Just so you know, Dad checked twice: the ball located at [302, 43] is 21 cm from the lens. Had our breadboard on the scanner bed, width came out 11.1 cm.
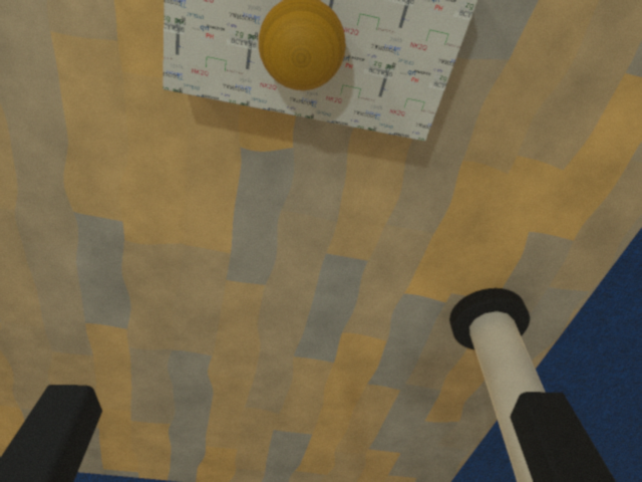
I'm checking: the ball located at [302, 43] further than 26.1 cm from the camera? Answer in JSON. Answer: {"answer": false}
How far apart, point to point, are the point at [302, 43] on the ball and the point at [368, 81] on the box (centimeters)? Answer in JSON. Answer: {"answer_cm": 6.1}
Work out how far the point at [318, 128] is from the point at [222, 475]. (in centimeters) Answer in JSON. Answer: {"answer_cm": 46.9}
